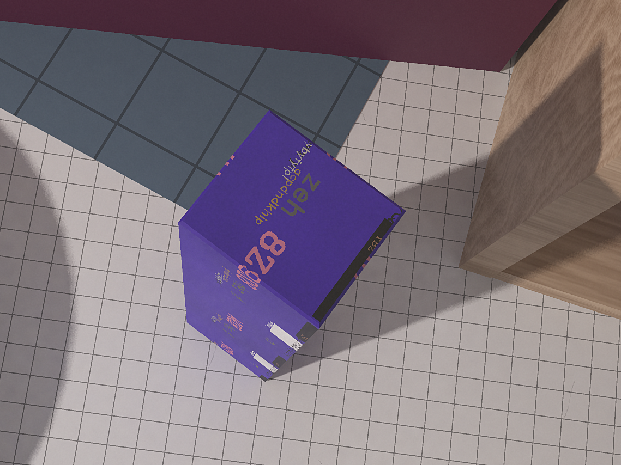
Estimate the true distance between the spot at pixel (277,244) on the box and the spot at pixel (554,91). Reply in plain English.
It comes to 7.1 inches.

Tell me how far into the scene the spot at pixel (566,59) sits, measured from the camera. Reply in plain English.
Its depth is about 14.7 inches.

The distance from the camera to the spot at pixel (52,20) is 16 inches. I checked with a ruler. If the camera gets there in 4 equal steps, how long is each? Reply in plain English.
That comes to 4 inches.

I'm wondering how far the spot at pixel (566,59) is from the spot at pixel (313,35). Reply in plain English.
I get 4.3 inches.

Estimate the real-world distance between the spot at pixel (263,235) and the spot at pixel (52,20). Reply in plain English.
I get 9 inches.

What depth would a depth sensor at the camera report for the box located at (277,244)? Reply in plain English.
8.6 inches from the camera.

